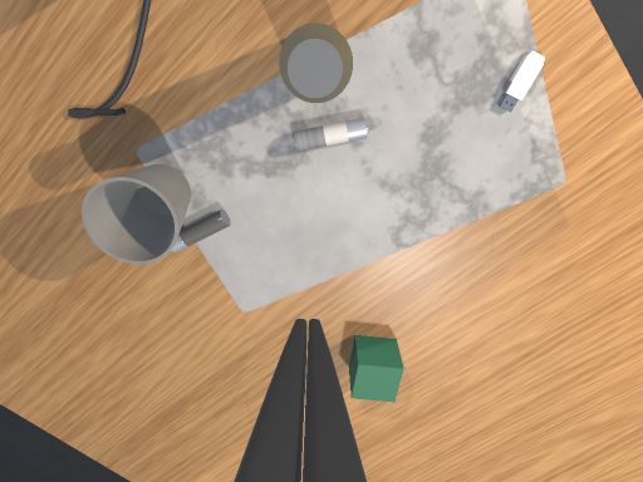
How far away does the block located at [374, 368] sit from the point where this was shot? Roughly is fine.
Approximately 45 cm

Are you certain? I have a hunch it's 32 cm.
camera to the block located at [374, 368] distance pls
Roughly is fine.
Approximately 45 cm

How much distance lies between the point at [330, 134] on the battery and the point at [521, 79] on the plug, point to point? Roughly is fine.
Approximately 17 cm

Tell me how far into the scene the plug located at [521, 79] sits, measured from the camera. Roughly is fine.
Approximately 36 cm

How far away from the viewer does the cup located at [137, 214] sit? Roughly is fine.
Approximately 40 cm

